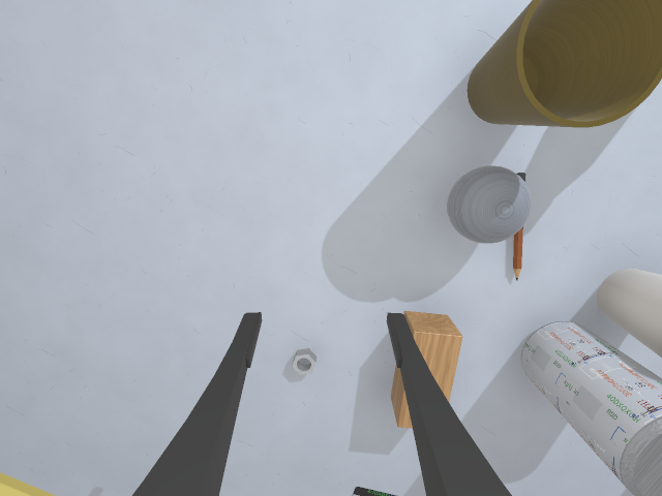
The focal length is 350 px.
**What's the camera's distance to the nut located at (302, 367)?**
319 mm

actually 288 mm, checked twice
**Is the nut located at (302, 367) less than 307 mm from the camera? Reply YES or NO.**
YES

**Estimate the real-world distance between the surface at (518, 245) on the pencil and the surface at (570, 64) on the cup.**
119 mm

